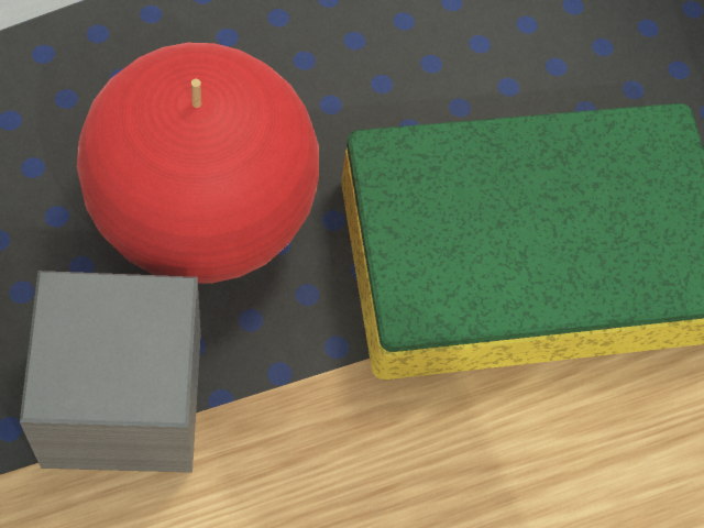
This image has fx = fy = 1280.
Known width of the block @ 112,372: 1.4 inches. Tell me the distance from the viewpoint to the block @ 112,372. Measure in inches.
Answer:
About 10.5 inches.
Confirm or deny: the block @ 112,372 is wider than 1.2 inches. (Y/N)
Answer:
Y.
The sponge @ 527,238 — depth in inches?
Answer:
About 11.8 inches.
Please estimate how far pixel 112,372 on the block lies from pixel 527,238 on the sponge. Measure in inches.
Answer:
About 4 inches.
